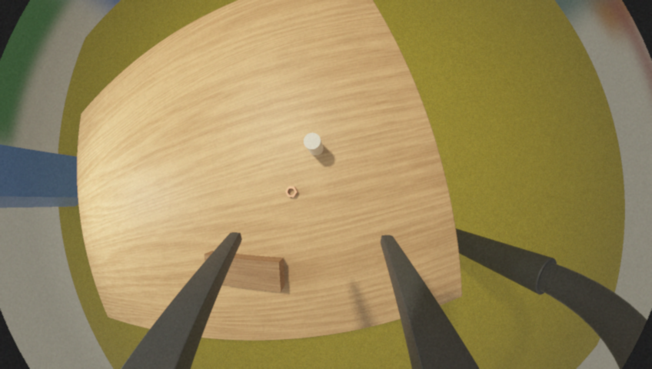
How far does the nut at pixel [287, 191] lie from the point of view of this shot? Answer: approximately 333mm
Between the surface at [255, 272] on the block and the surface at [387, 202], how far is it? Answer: approximately 236mm
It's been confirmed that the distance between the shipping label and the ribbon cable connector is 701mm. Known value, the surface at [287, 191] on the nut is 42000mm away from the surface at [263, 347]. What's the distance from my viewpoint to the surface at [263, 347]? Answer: approximately 1246mm
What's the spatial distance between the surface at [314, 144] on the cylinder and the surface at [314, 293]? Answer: approximately 239mm
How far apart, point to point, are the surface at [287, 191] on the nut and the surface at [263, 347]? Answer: That 42000mm doesn't fit this picture. I'd estimate 1564mm.
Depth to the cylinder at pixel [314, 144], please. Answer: approximately 289mm
